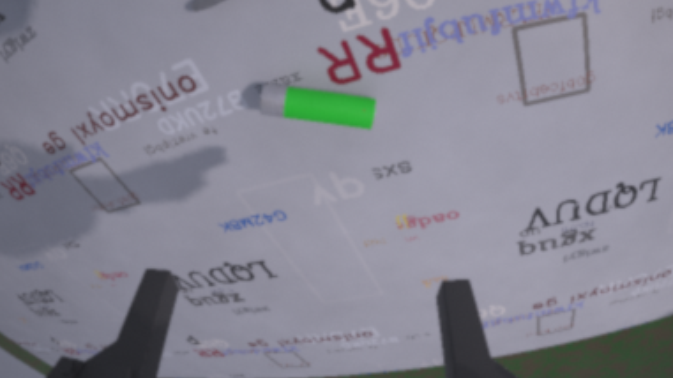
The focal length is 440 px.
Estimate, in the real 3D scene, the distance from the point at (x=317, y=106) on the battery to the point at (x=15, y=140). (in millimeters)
205
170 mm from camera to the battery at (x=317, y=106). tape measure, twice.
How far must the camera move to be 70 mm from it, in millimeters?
100
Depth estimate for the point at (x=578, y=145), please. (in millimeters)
187
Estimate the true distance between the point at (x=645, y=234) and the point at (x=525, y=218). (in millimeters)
94
